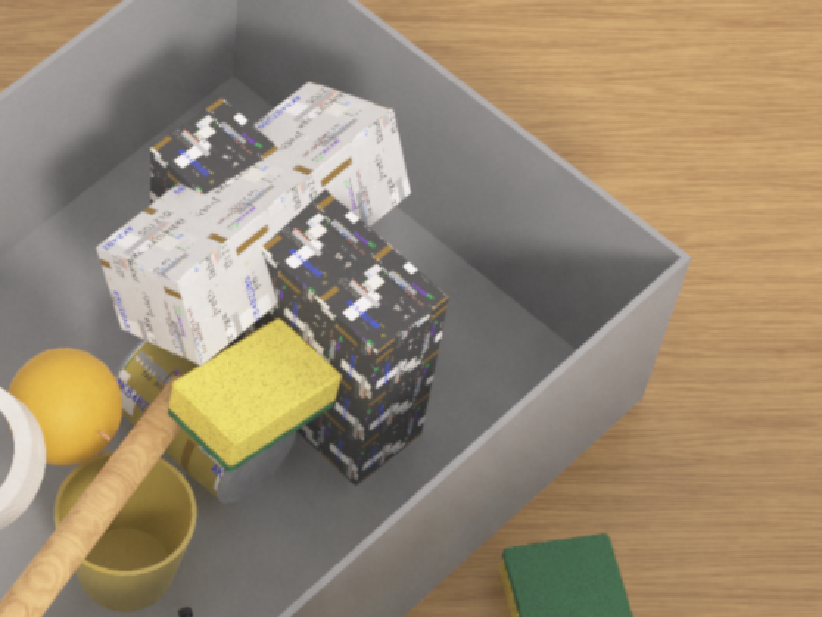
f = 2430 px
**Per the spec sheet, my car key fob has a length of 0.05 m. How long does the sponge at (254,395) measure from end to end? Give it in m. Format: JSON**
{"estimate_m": 0.1}

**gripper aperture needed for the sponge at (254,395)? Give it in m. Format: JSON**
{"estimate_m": 0.07}

